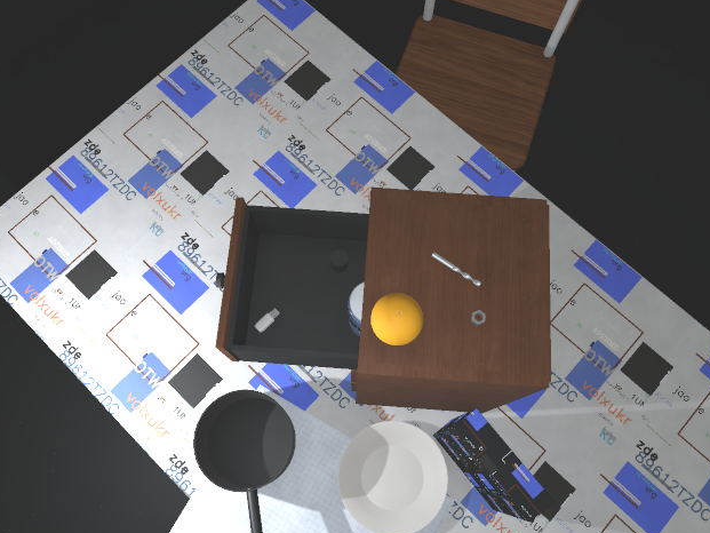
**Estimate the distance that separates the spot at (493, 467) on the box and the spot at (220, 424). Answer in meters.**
0.619 m.

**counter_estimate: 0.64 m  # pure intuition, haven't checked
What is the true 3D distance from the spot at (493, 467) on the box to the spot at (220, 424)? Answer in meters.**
0.619 m.

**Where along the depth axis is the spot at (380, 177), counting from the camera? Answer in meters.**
1.609 m.

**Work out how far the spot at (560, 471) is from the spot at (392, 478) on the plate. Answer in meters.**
0.365 m.

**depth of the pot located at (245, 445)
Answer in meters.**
1.418 m.

